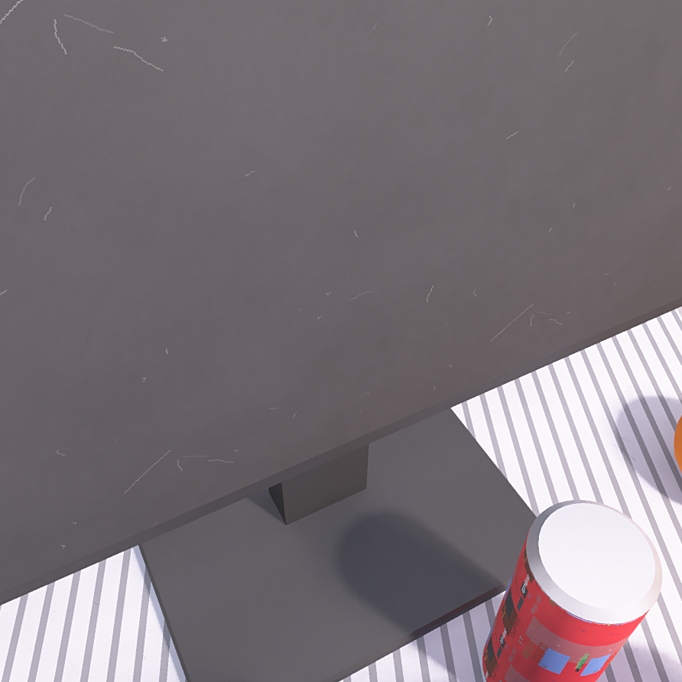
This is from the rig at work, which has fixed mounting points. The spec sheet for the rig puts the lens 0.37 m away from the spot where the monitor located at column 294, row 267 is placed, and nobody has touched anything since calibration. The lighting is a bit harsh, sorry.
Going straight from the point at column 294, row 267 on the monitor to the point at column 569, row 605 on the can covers 0.219 m.
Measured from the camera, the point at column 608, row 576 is 0.377 m away.
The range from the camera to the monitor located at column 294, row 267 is 0.37 m.
